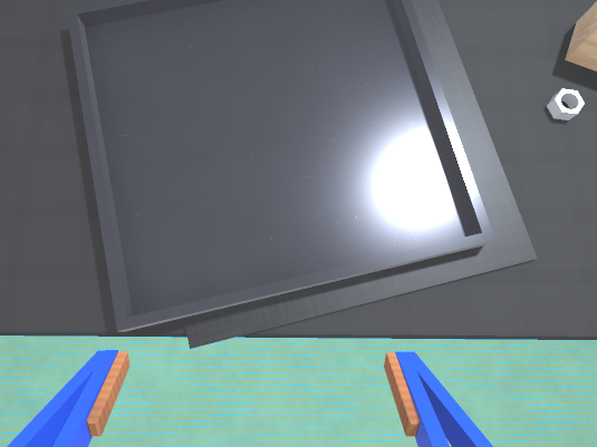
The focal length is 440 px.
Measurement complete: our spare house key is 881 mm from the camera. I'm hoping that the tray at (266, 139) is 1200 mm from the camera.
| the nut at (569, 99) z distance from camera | 283 mm |
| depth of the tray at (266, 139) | 262 mm |
